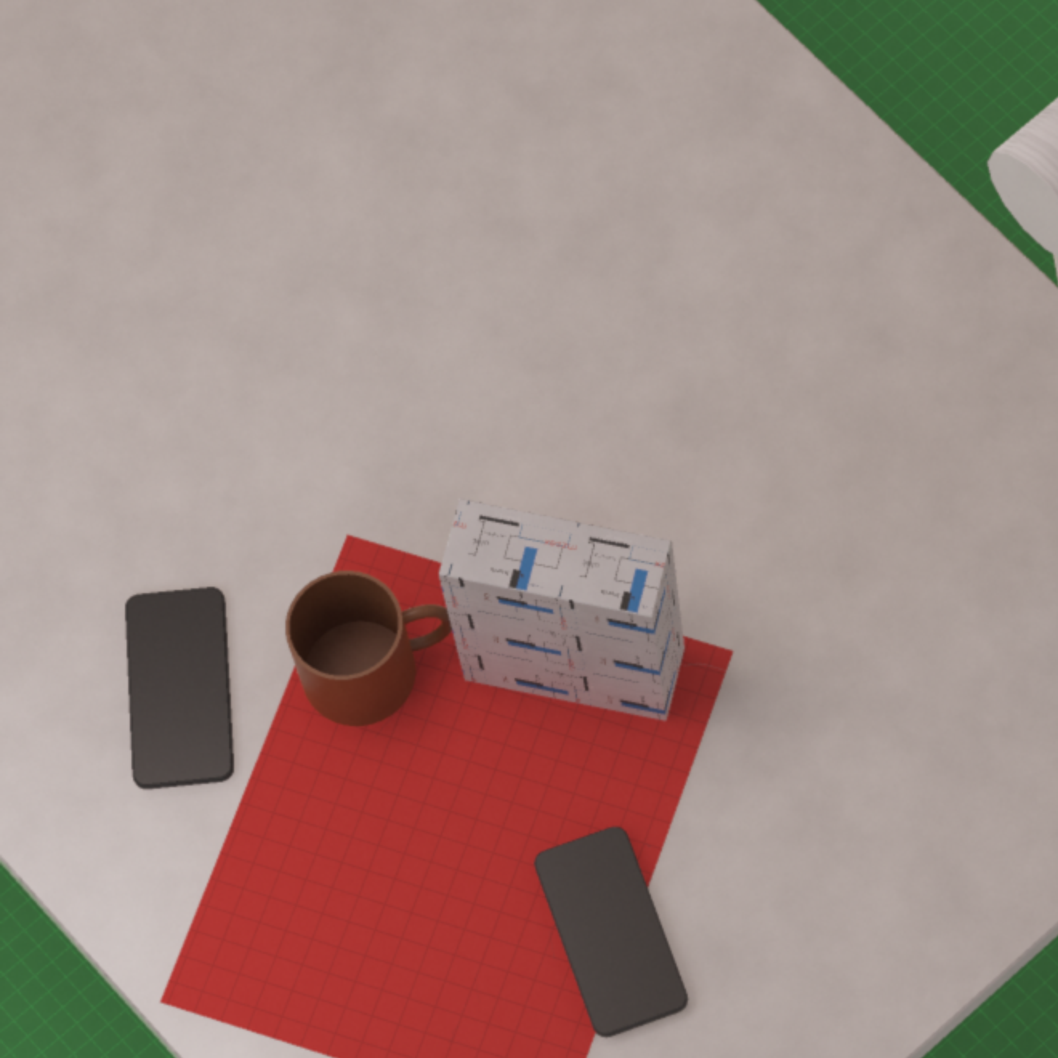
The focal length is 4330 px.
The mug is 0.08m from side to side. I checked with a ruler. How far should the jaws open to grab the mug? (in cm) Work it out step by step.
True span ≈ 8.0 cm, as given
No estimate is needed, so the answer is 8.0 cm.
